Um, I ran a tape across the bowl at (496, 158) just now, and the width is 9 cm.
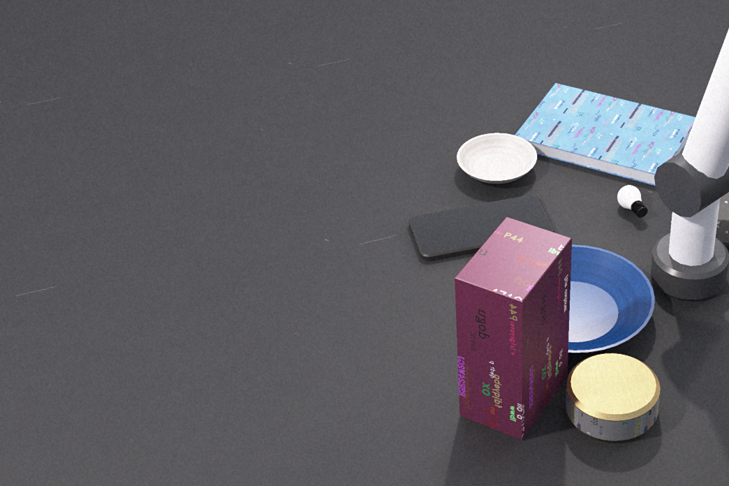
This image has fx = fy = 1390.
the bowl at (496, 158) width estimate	9 cm.
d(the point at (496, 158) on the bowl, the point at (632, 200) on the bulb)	18 cm.
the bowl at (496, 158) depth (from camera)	159 cm.
